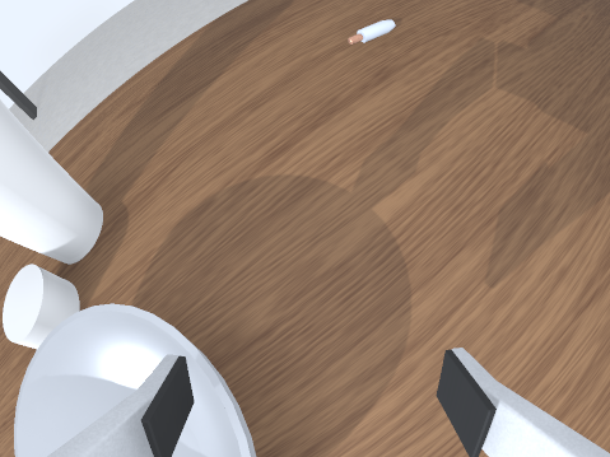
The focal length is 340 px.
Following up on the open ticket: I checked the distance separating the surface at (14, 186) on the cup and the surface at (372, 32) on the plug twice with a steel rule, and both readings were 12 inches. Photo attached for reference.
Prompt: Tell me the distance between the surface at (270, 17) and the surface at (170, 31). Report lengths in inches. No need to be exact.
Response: 127 inches

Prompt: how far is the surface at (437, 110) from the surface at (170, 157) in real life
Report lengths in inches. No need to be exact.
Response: 8 inches

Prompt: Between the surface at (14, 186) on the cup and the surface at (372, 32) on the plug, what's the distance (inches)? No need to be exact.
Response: 12 inches

